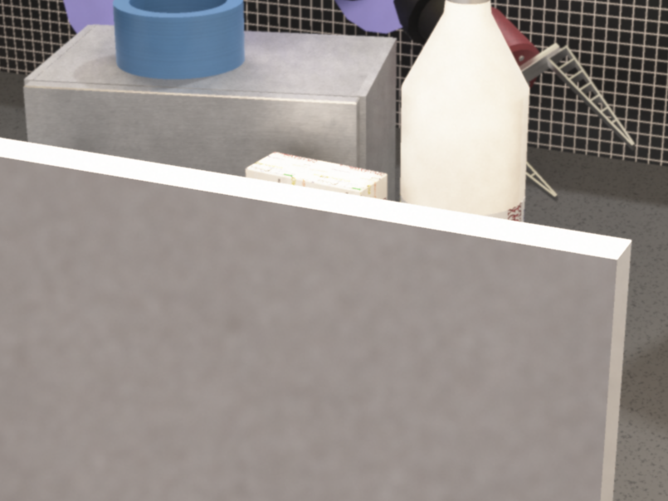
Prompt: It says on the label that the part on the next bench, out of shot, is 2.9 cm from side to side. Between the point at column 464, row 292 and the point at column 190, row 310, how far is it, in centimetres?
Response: 12.9 cm.

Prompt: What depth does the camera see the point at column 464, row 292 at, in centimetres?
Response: 65.3 cm.

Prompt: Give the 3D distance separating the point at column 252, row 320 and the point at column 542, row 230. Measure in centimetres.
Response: 13.4 cm.

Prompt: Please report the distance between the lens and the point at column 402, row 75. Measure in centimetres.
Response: 189 cm.

